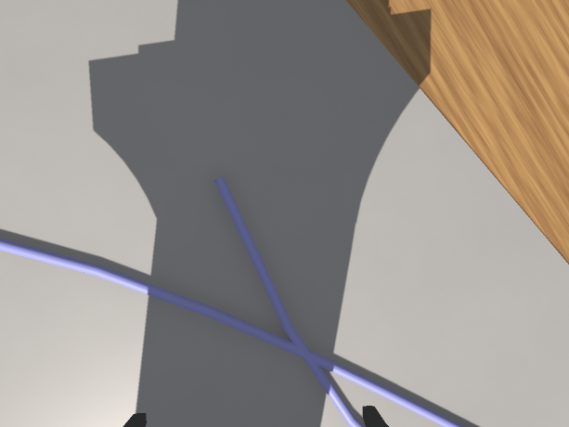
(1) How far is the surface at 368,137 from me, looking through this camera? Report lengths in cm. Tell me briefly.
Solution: Roughly 20.2 cm.
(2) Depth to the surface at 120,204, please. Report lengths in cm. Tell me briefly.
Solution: Around 18.6 cm.
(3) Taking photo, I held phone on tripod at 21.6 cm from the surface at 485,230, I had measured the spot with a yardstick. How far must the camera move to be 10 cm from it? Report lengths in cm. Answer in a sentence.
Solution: It works out to 11.6 cm.
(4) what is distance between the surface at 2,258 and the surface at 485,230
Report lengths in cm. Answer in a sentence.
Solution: I get 20.9 cm.
